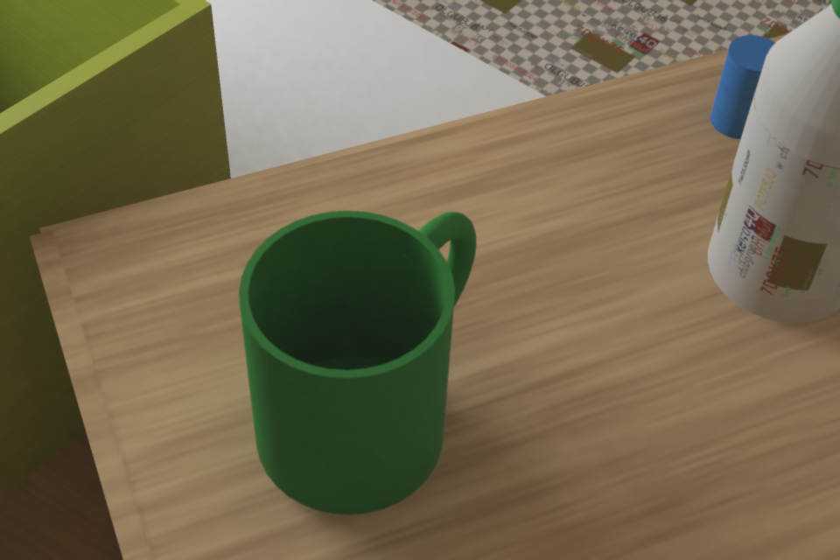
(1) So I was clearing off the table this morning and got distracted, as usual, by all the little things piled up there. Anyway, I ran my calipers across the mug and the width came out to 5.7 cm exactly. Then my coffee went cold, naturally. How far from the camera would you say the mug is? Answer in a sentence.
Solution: The depth of the mug is 42.3 cm.
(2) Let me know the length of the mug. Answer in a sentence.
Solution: The span of the mug along its longest direction is 9.2 cm.
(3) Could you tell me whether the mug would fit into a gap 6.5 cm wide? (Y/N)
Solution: Y
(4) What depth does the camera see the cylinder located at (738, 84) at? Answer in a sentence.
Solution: The camera sees the cylinder located at (738, 84) at a depth of 49.5 cm.
